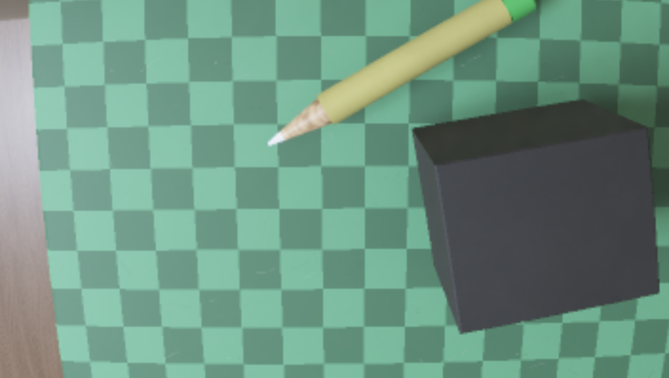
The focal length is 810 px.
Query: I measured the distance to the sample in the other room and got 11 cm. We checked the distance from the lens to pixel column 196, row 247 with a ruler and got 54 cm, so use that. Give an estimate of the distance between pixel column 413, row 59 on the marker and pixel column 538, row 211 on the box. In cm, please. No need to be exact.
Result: 13 cm
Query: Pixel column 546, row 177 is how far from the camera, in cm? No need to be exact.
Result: 41 cm
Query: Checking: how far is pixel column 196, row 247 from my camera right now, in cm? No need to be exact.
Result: 54 cm
